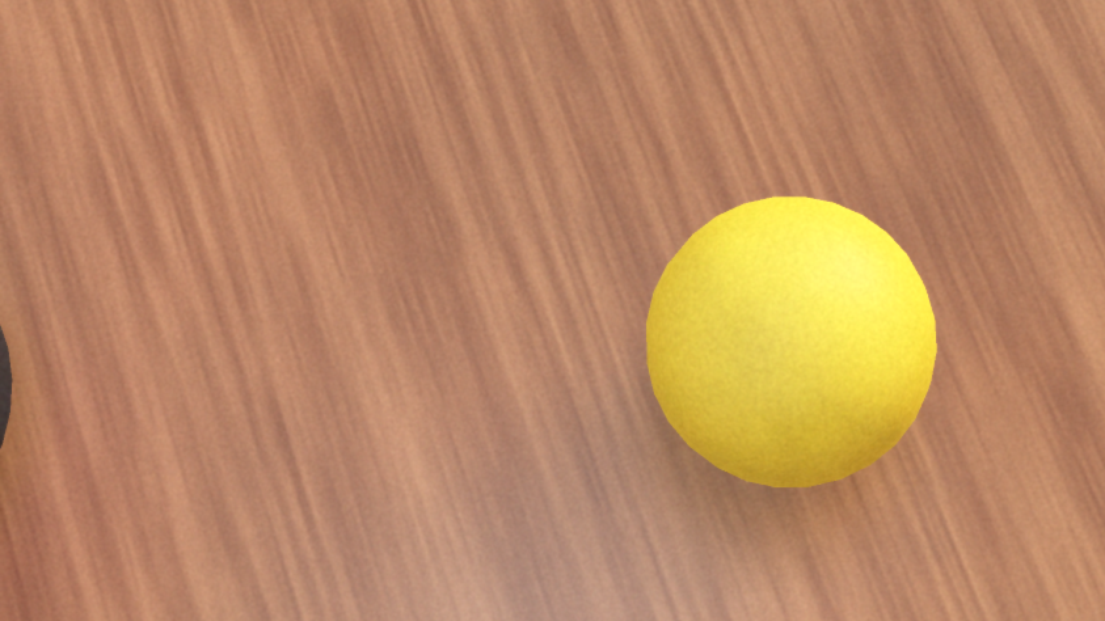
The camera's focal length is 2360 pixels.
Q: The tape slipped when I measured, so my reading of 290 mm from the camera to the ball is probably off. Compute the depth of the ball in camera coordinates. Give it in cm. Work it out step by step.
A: Actual span ≈ 3.9 cm
Edge pixels: (646, 341), (935, 341)
Apparent span = 935 − 646 = 289 px
Distance = focal length × actual span / apparent span = 2360 × 3.9 / 289 = 31.8 cm
